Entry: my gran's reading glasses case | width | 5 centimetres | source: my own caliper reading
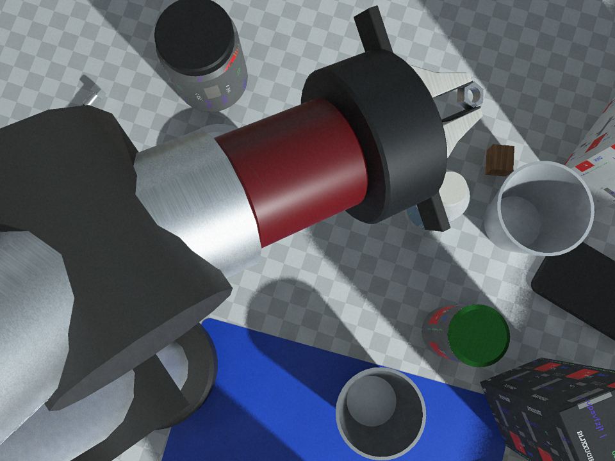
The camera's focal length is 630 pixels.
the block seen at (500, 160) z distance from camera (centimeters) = 66
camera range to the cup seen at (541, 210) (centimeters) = 67
